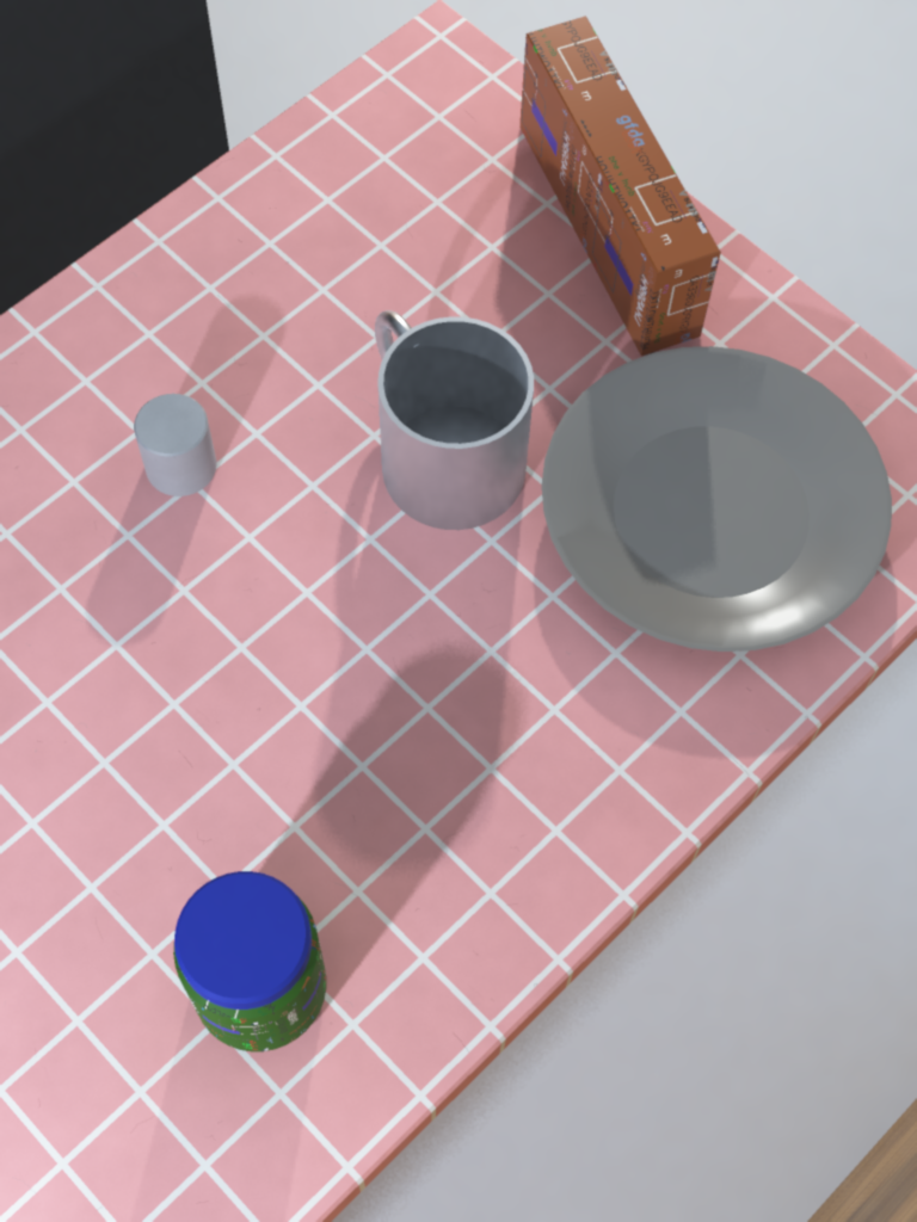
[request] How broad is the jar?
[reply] 6.6 centimeters
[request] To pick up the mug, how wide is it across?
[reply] 8.1 centimeters
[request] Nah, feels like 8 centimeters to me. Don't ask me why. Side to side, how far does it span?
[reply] 8.1 centimeters
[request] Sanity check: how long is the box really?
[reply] 21 centimeters
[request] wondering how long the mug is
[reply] 12.1 centimeters
